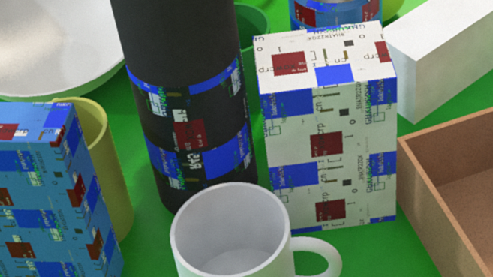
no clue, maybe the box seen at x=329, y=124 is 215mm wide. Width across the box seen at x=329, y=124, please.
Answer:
Roughly 98mm
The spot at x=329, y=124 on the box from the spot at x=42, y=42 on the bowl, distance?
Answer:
Roughly 413mm
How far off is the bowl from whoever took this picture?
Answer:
Roughly 919mm
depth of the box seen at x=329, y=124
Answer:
Roughly 639mm
